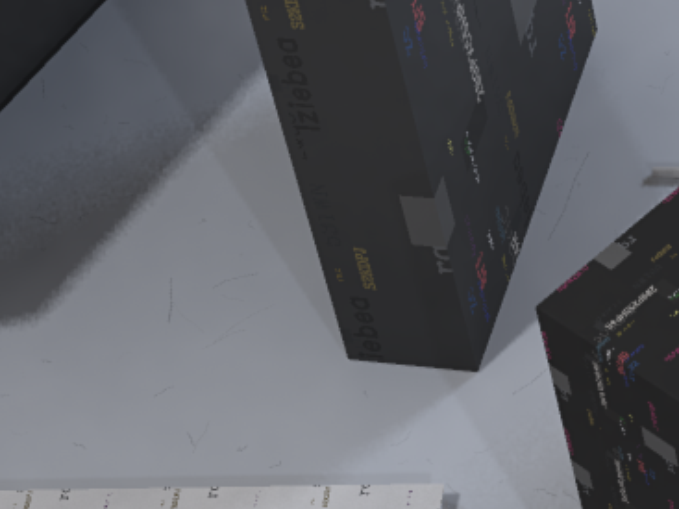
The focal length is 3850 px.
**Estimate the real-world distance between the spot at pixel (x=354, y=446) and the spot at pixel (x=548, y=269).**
0.4 feet

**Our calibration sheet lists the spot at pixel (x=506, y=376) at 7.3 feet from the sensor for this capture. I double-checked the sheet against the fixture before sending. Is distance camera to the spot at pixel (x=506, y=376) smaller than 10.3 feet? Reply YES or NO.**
YES

